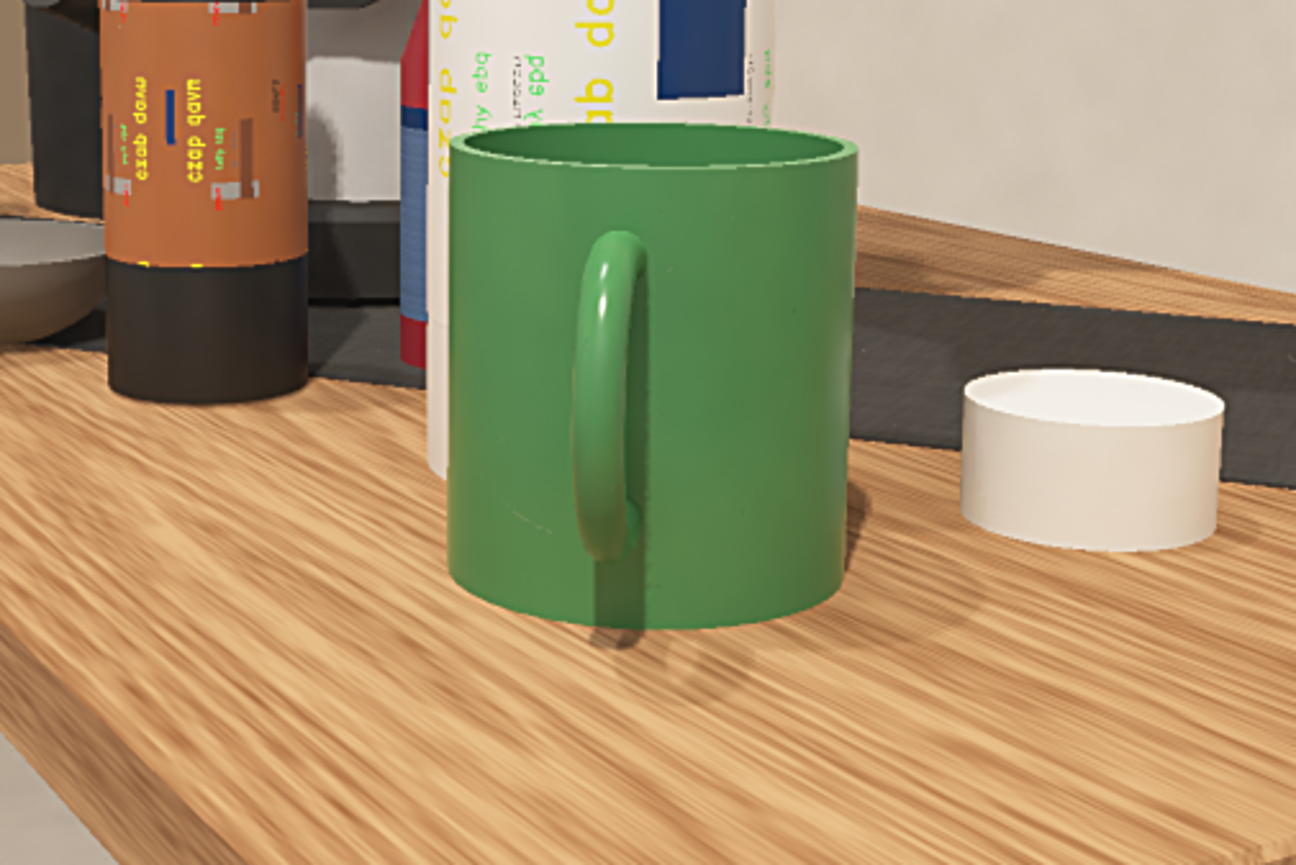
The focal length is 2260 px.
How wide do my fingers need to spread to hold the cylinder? about 57 mm
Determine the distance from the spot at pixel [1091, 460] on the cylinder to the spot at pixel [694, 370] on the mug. about 117 mm
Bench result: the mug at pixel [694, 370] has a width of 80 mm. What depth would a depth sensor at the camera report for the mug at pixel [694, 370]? about 425 mm
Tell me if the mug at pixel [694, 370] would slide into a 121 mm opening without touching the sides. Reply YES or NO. YES
